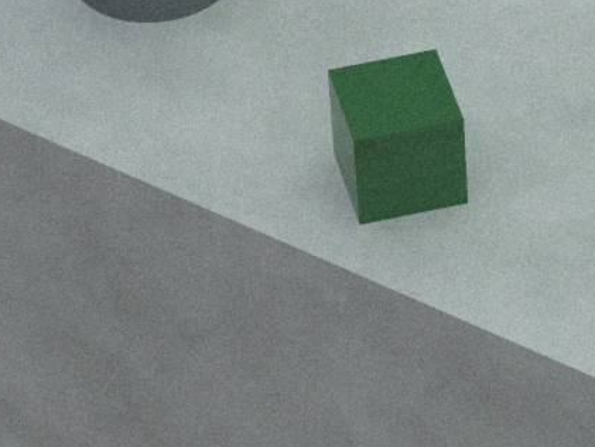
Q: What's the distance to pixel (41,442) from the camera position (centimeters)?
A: 127.3
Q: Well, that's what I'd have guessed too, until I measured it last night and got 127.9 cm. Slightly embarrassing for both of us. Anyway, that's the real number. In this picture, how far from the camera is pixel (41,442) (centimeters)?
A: 127.9
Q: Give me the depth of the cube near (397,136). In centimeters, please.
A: 112.4
